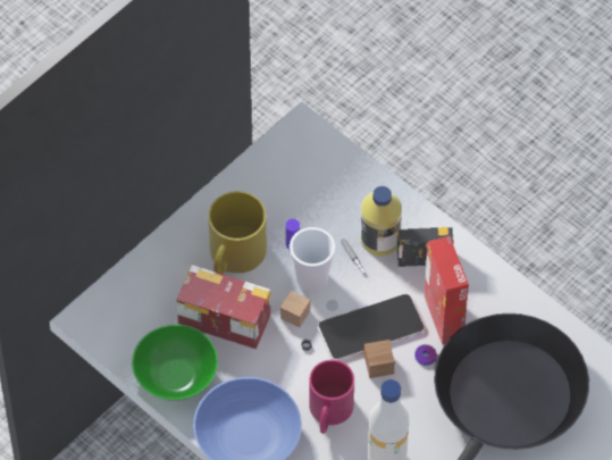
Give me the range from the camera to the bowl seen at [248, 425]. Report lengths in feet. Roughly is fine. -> 15 feet
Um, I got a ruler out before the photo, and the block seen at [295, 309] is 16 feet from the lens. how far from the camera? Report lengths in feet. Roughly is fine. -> 16 feet
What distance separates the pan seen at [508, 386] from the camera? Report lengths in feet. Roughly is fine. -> 16 feet
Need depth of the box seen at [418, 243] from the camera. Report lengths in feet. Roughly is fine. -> 16 feet
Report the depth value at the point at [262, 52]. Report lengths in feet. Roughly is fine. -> 20 feet
